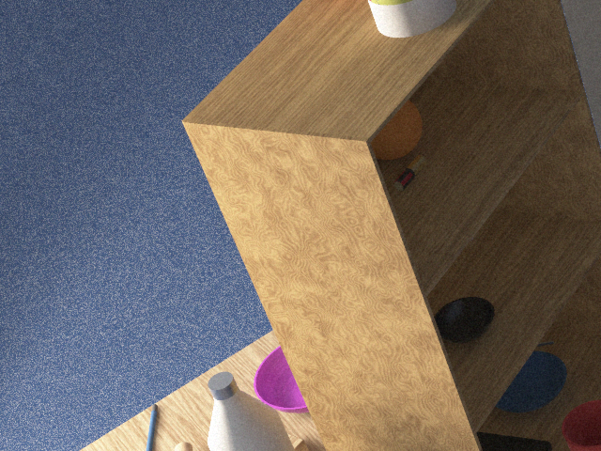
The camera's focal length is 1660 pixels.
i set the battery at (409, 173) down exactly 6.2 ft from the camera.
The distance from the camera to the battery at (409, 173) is 6.2 ft.
